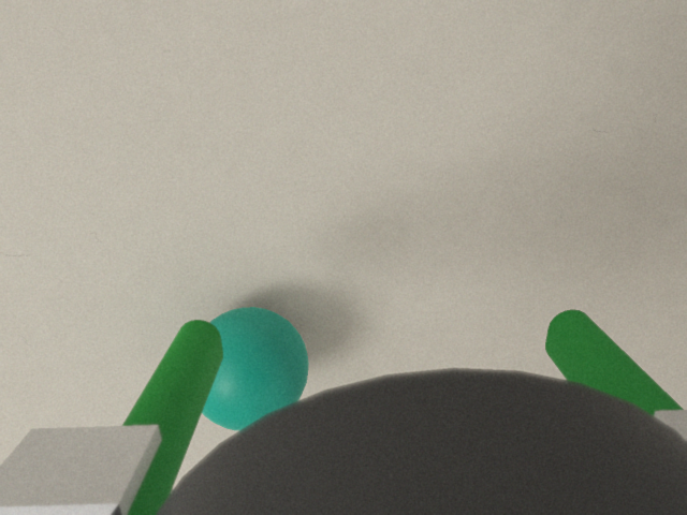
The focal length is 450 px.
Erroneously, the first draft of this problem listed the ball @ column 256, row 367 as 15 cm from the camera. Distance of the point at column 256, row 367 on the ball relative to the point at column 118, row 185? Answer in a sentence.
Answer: A straight line from the point at column 256, row 367 on the ball to the point at column 118, row 185 would be 6.7 cm long.
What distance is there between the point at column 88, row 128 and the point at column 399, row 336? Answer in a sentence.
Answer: Taking depth into account, the point at column 88, row 128 and the point at column 399, row 336 are 13.2 cm apart.
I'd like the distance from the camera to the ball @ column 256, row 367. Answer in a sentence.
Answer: Along the camera's viewing axis, the ball @ column 256, row 367 is 13.2 cm out.
